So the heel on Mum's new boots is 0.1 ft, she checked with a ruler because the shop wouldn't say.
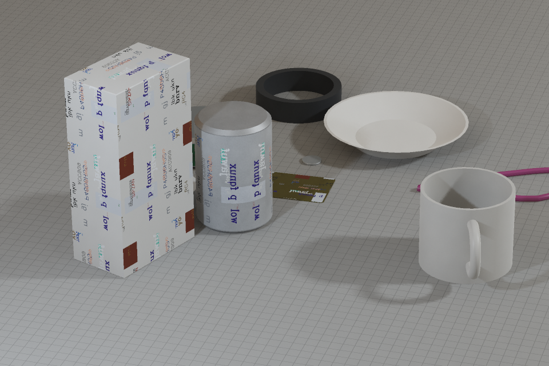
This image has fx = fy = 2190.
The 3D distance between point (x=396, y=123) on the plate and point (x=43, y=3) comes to 1.8 ft.
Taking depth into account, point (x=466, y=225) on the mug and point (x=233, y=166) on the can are 0.8 ft apart.
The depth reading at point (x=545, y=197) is 7.1 ft.
